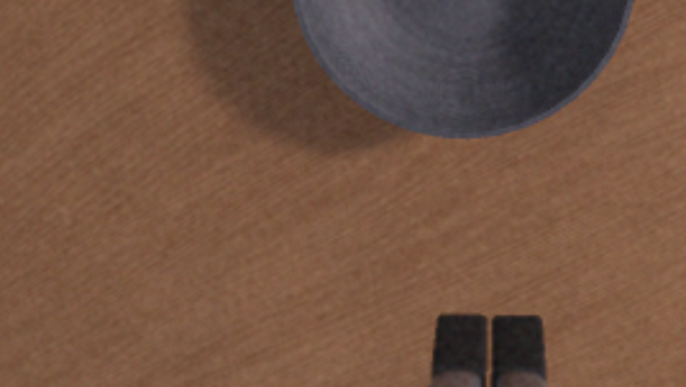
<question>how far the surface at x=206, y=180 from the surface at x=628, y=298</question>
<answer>Approx. 25 centimetres</answer>
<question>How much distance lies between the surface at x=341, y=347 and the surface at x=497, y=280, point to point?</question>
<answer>Approx. 10.4 centimetres</answer>
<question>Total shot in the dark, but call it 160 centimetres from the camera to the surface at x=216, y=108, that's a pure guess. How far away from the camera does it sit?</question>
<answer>Approx. 46 centimetres</answer>
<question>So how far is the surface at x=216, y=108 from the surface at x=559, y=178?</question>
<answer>Approx. 18.9 centimetres</answer>
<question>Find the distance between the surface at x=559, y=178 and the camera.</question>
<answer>Approx. 44.4 centimetres</answer>
